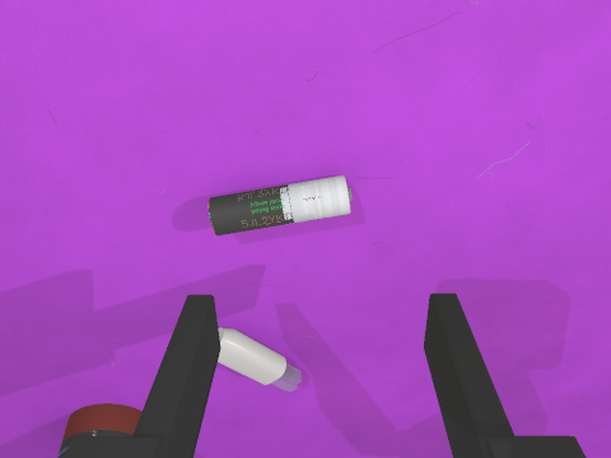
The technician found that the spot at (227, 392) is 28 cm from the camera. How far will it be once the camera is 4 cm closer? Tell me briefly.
That comes to 24 cm.

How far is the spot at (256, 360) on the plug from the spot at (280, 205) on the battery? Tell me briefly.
I get 9.8 cm.

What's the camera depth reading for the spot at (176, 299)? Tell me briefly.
It's 22.4 cm away.

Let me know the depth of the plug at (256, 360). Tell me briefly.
The camera is 24.1 cm from the plug at (256, 360).

